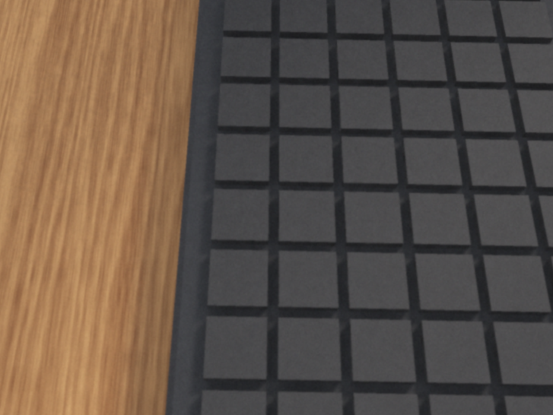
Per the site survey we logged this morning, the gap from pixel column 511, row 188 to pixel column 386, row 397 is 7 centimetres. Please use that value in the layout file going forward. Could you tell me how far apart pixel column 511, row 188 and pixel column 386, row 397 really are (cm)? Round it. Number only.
7
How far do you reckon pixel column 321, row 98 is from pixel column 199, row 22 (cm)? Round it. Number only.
5
